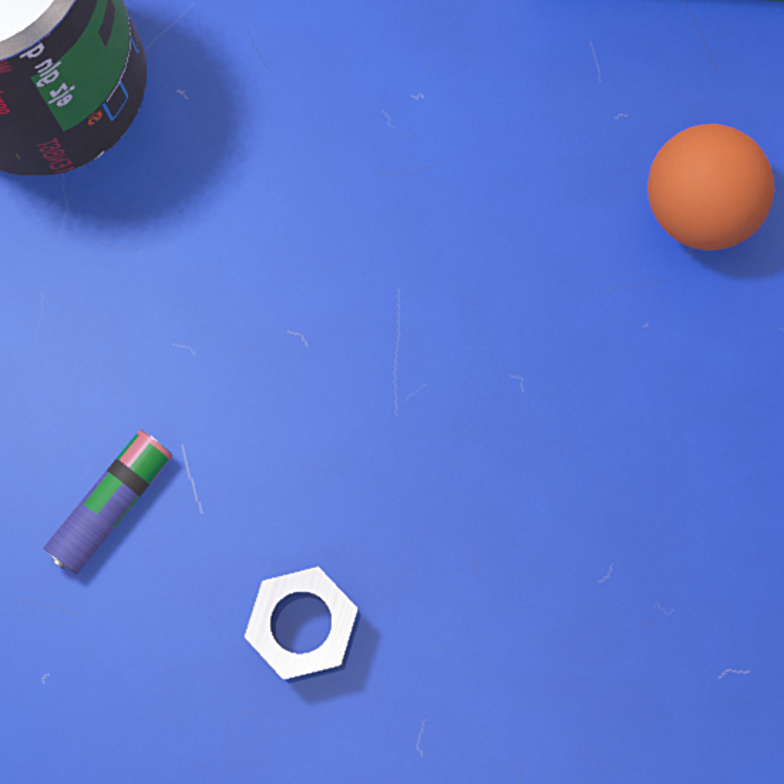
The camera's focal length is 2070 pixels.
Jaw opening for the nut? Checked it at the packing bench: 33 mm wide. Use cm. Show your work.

True size = 3.3 cm (from the question)
Answer: 3.3 cm
